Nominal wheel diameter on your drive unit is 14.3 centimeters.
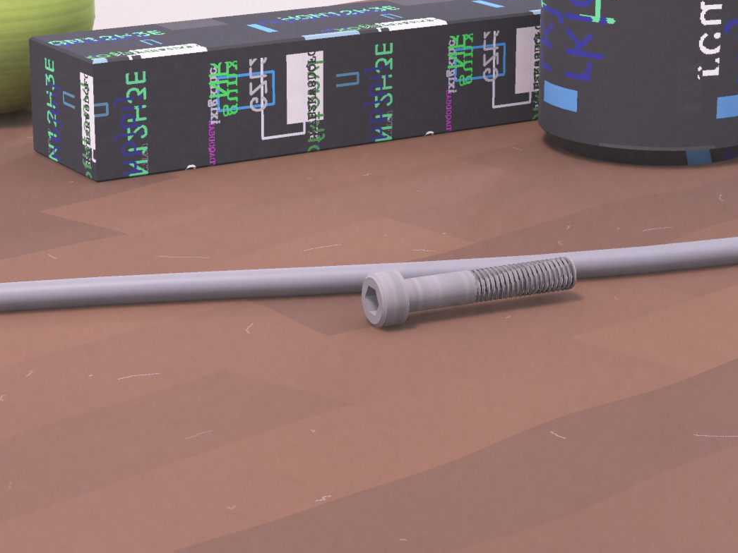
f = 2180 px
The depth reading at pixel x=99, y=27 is 326 centimeters.
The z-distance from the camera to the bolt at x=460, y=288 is 49.9 centimeters.
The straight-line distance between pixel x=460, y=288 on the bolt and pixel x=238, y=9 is 274.2 centimeters.
